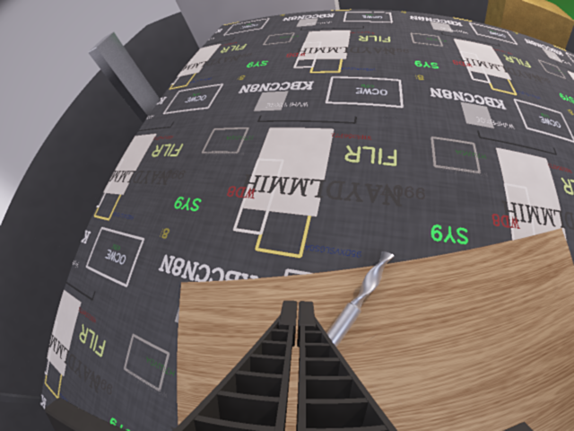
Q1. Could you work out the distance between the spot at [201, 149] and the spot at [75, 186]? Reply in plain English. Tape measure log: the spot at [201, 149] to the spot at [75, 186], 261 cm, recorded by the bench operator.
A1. A straight line from the spot at [201, 149] to the spot at [75, 186] would be 261 cm long.

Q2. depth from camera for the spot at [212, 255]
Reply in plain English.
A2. The distance from the camera to the spot at [212, 255] is 26.5 cm.

